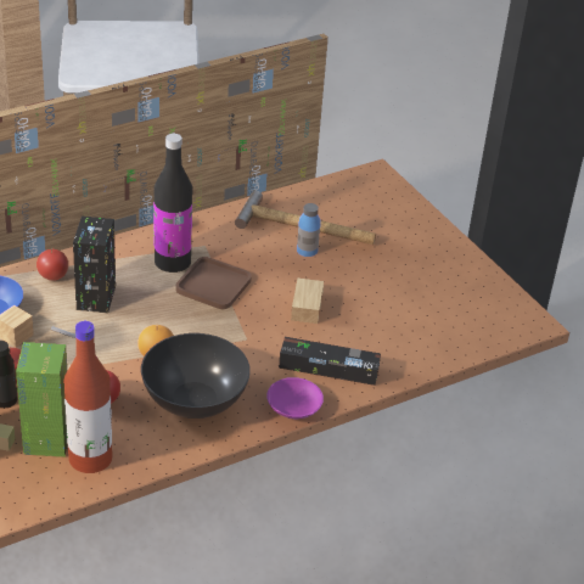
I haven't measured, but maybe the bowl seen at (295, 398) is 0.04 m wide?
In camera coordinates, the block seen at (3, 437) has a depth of 2.36 m.
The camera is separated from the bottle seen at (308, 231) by 2.78 m.
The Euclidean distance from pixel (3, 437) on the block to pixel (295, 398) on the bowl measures 0.53 m.
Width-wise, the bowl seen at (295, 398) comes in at 0.1 m.
